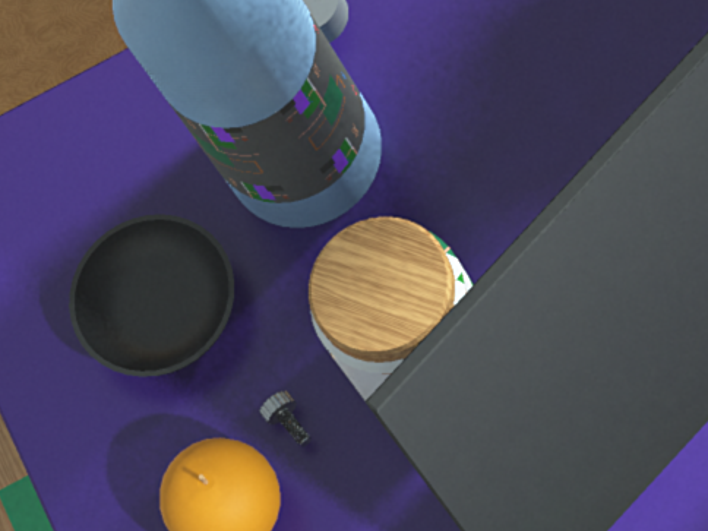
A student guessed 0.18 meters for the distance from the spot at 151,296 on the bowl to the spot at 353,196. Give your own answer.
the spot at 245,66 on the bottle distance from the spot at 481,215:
0.23 meters
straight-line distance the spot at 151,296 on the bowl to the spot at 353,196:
0.12 meters
